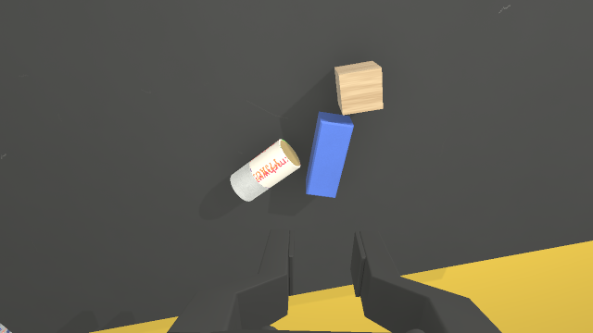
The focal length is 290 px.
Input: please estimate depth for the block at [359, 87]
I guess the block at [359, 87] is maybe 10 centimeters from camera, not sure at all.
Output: 18.4 centimeters
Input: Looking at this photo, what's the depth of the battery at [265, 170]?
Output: 21.4 centimeters
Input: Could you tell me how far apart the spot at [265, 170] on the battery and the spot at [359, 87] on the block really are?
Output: 8.7 centimeters
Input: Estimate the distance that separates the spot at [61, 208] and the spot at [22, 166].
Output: 4.6 centimeters
